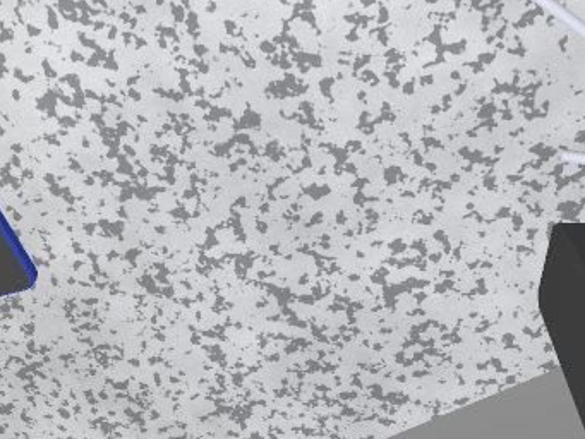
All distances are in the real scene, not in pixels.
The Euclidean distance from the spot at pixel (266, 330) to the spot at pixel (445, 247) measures 11.3 centimeters.
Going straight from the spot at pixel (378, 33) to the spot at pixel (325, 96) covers 4 centimeters.
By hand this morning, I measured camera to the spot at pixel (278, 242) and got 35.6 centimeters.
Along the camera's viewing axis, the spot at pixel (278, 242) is 35.6 centimeters out.
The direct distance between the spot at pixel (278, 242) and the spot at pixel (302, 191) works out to 3.3 centimeters.
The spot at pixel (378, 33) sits 29.1 centimeters from the camera.
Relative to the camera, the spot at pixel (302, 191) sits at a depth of 33.8 centimeters.
